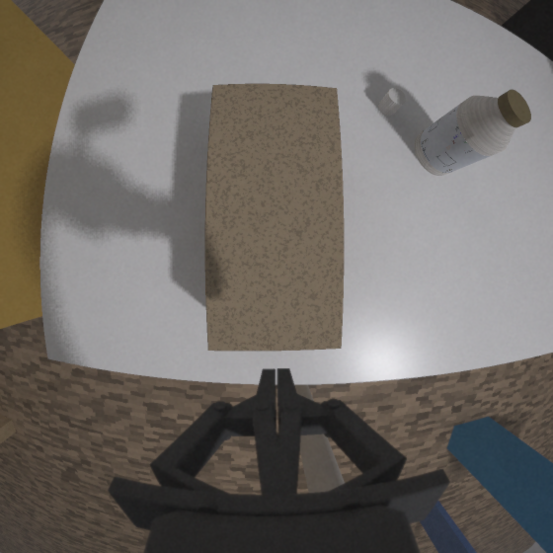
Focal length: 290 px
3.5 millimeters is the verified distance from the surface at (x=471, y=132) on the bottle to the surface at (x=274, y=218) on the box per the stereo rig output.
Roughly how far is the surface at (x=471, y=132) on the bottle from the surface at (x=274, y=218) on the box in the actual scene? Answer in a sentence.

It looks closer to 187 millimeters, so I'd double-check that 3.5 millimeters.

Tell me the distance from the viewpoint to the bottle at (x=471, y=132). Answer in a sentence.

The bottle at (x=471, y=132) sits about 180 millimeters away.

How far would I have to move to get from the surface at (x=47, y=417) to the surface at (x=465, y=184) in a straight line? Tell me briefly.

Somewhere around 2020 millimeters.

